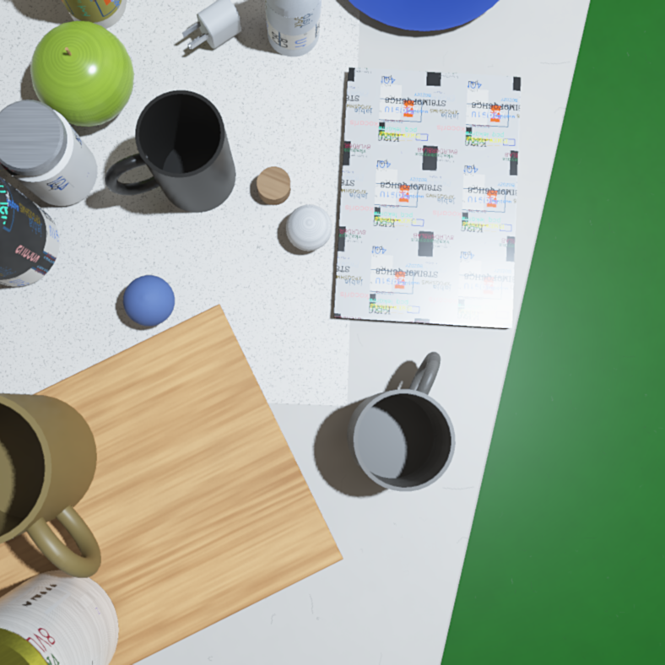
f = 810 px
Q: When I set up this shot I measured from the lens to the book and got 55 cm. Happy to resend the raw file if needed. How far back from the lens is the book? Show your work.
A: Distance ≈ 55.0 cm (from the question)
Answer: 55.0 cm
